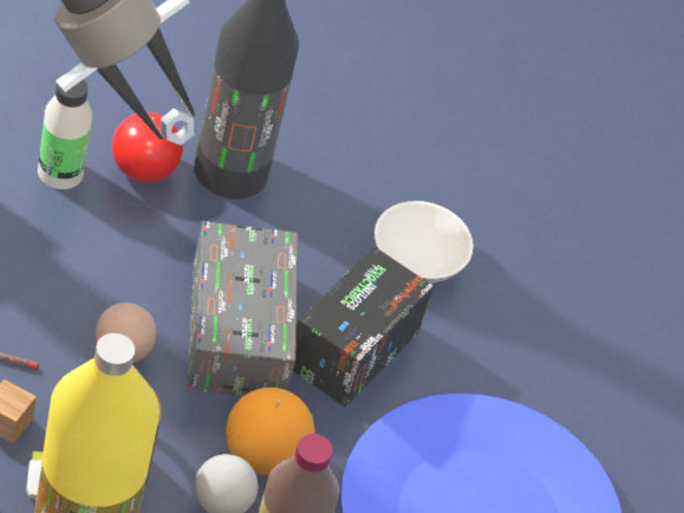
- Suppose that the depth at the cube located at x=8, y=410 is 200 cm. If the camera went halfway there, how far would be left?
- 100 cm.
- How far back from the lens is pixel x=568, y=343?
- 219 cm.
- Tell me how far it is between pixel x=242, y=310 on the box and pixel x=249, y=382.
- 6 cm.
